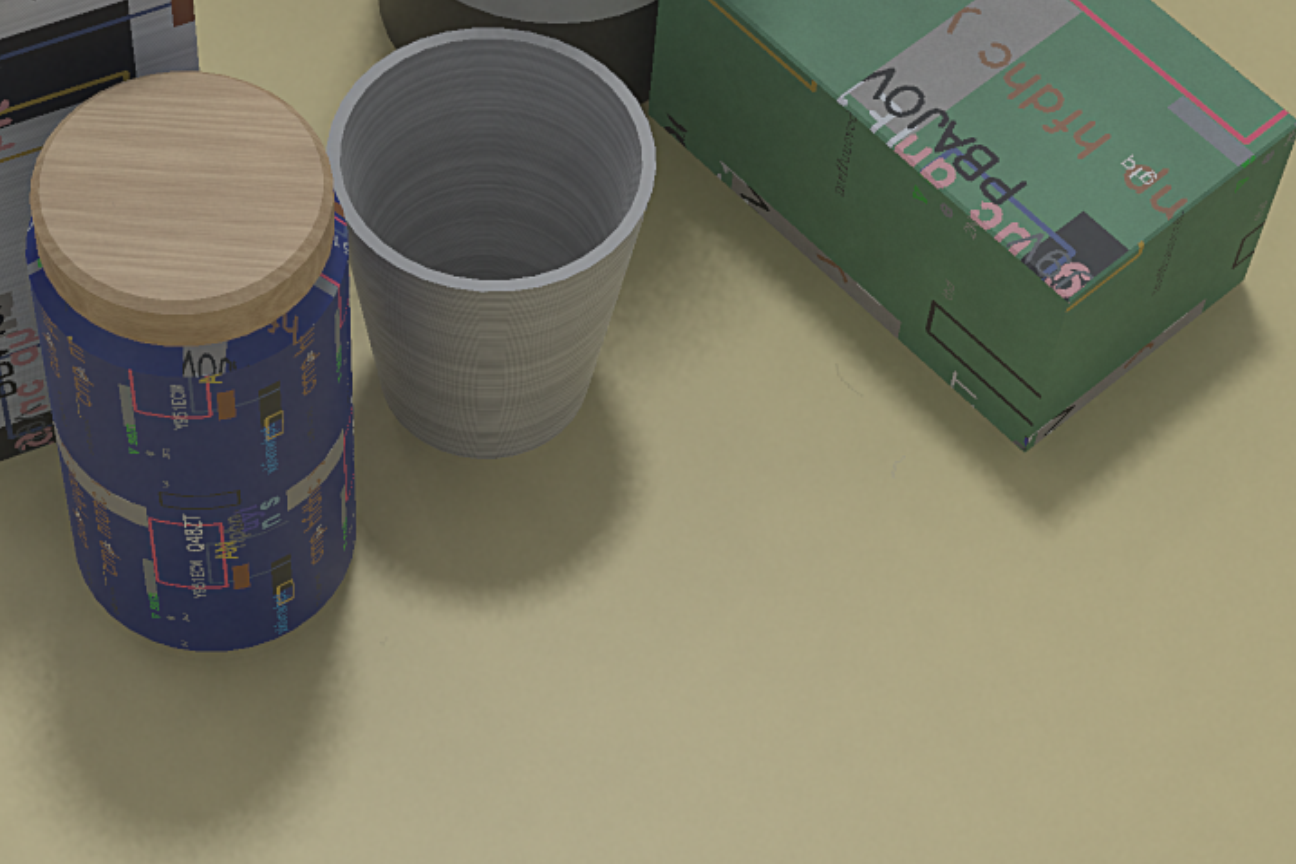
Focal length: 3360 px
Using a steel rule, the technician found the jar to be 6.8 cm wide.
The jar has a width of 6.8 cm.
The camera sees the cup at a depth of 85 cm.
